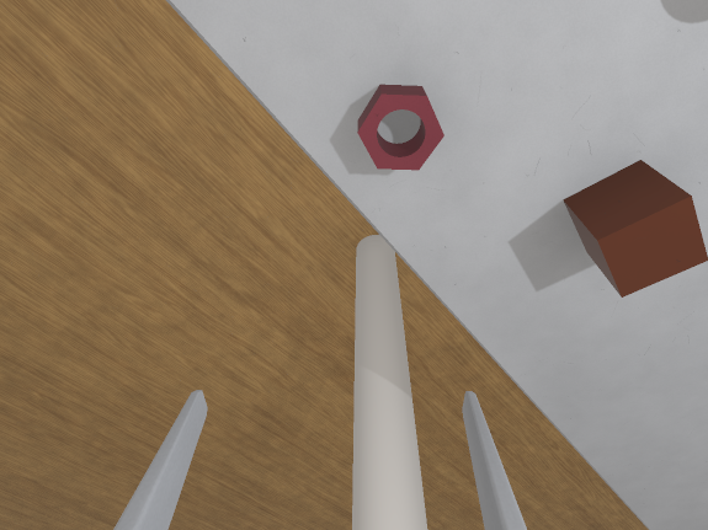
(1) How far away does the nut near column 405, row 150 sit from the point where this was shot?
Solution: approx. 193 millimeters
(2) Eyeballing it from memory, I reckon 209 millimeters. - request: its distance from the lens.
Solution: approx. 193 millimeters
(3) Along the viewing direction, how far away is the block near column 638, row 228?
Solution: approx. 182 millimeters
